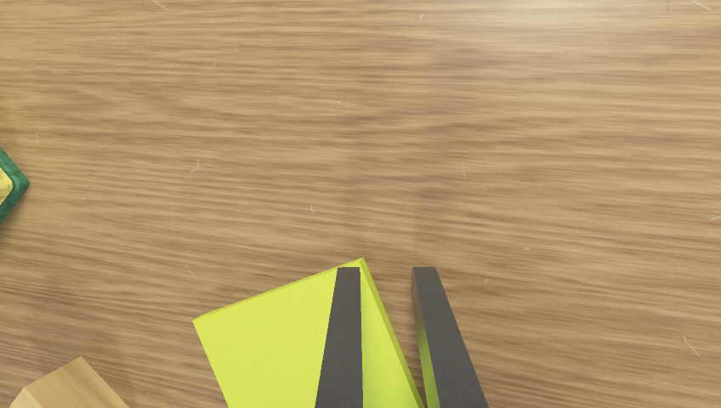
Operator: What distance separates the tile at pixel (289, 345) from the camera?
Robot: 0.17 m
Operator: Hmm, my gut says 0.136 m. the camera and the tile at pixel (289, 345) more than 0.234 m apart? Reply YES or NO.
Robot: NO
